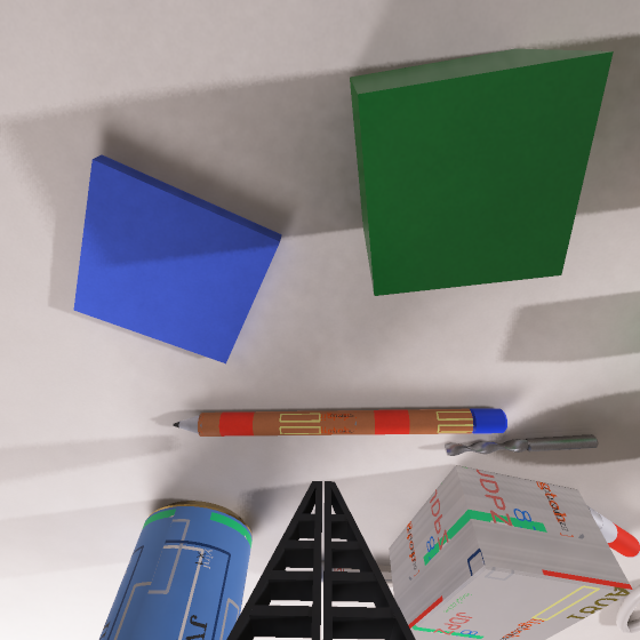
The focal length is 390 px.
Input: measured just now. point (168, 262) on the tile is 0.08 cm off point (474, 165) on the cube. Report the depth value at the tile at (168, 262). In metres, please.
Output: 0.107 metres
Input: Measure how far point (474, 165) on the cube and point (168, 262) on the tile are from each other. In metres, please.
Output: That 0.08 cm doesn't fit this picture. I'd estimate 0.08 metres.
